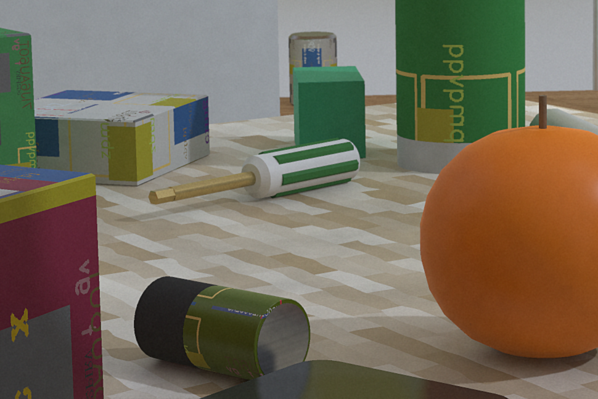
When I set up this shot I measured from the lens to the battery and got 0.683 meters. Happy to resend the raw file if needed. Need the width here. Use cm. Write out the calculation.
Distance = 68.3 cm, as given
Endpoints: (214, 371), (230, 287)
Apparent size = √((230 − 214)² + (371 − 287)²) = 86 px
Focal length ≈ 1910 px
True size = distance × apparent size / focal length = 68.3 × 86 / 1910 = 3.1 cm
